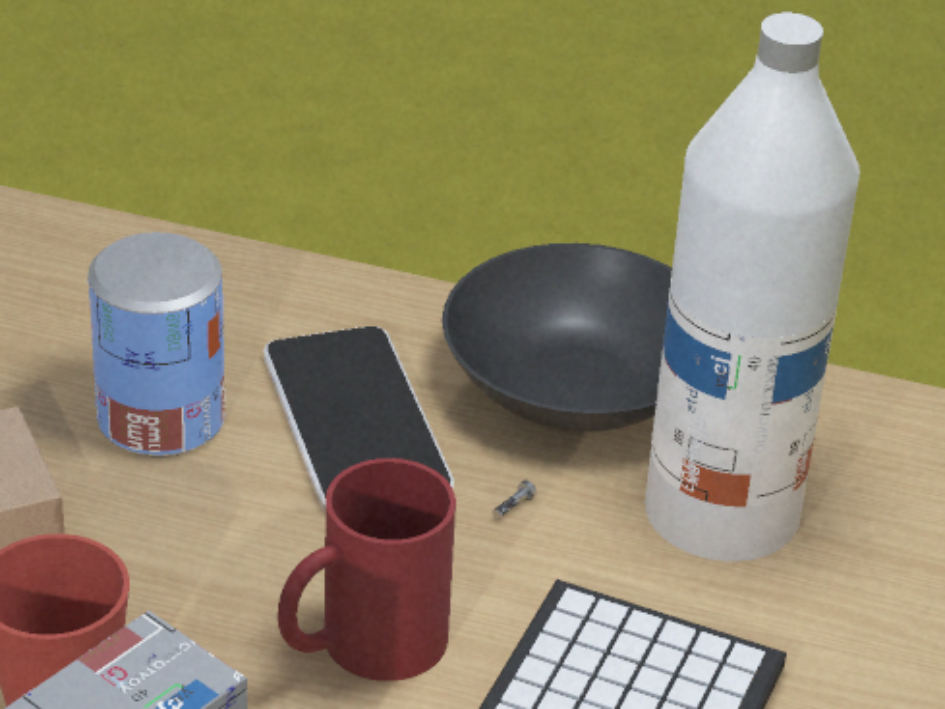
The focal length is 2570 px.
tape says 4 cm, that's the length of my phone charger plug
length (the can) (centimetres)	13
